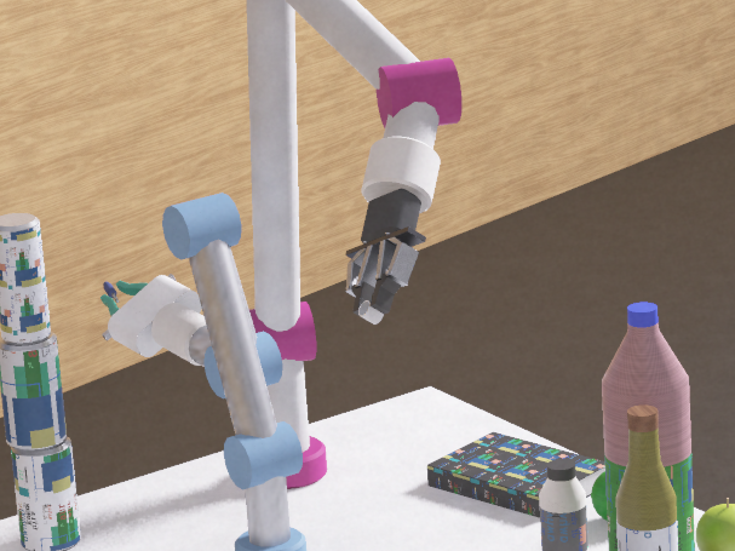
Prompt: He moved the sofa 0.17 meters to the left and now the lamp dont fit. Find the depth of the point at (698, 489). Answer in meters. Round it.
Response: 5.8

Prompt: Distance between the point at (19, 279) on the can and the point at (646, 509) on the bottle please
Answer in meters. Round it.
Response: 0.7

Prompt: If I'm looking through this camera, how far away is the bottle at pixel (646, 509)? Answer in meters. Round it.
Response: 3.2

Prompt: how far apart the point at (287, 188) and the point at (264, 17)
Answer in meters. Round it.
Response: 0.2

